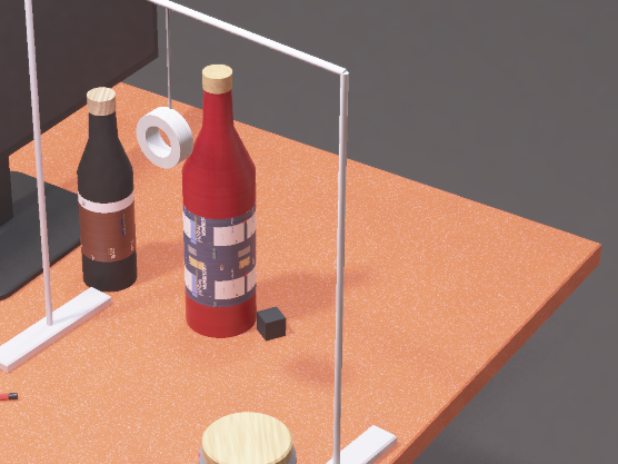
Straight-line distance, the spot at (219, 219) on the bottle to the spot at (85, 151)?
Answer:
Somewhere around 18 cm.
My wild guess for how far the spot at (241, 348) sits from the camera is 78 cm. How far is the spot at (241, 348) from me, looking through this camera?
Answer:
Roughly 230 cm.
